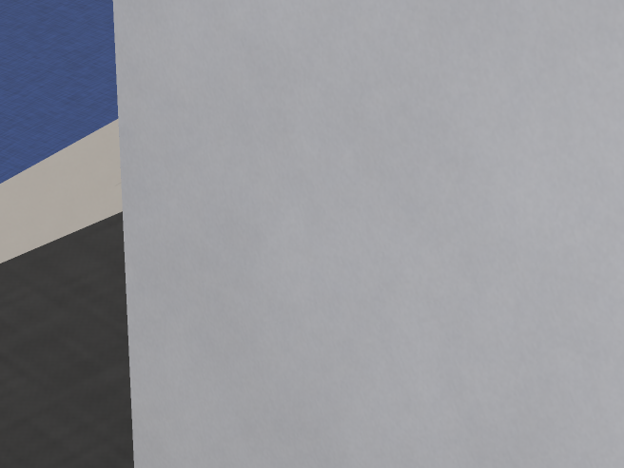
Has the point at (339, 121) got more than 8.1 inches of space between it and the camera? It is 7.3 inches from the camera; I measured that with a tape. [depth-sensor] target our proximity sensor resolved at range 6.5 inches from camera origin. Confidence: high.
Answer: no
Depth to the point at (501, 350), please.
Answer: 6.9 inches from the camera.
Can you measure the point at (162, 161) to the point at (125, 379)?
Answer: 6.2 inches
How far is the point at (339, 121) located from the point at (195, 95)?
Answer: It comes to 1.1 inches.
